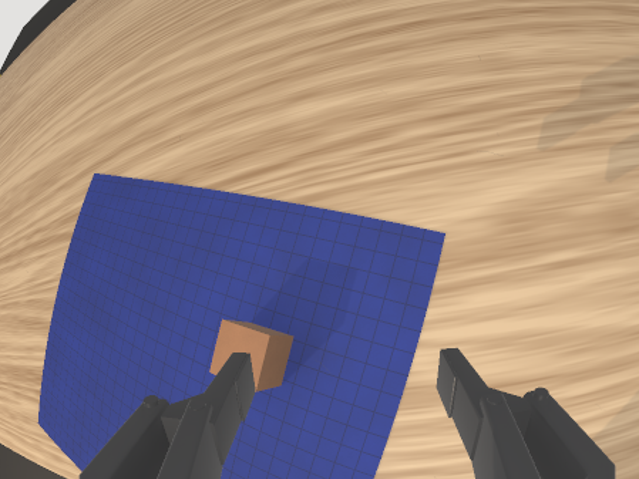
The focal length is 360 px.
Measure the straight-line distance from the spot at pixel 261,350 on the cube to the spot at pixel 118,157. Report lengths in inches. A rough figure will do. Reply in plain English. approx 12 in
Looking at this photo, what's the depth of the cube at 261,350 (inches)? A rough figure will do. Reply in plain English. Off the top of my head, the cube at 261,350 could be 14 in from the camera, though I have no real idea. It's roughly 8 in from the lens.
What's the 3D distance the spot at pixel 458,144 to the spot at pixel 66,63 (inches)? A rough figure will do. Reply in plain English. 29 in or so.
